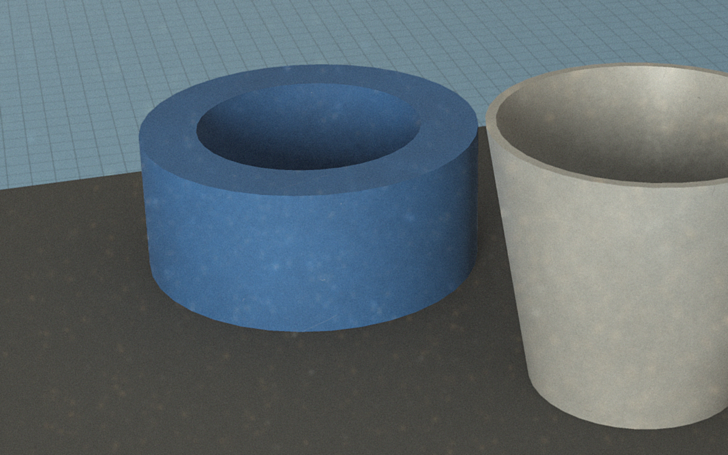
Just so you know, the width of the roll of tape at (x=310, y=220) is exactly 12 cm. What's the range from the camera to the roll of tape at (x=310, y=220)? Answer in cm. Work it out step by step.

True size: about 12.0 cm (your figure)
Endpoints: (144, 204), (477, 191)
Apparent size = sqrt((477 - 144)^2 + (204 - 191)^2) = 333 px
Focal length: about 1690 px
Depth = focal length * true size / apparent size = 1690 * 12.0 / 333 = 60.9 cm
